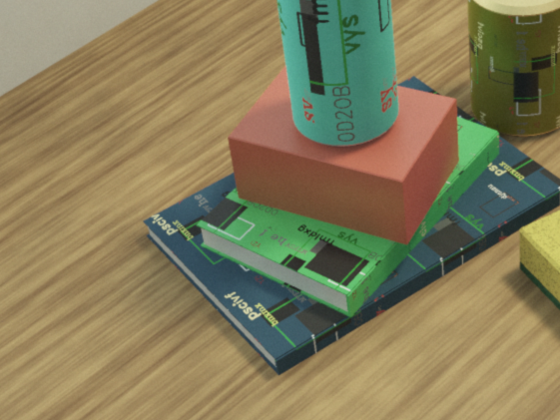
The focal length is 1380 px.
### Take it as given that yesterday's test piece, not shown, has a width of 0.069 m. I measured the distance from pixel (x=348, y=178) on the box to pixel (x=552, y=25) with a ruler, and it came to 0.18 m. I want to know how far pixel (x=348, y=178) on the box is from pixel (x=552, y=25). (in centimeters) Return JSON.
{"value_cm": 18}

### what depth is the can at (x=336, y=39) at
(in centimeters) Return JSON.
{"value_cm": 78.2}

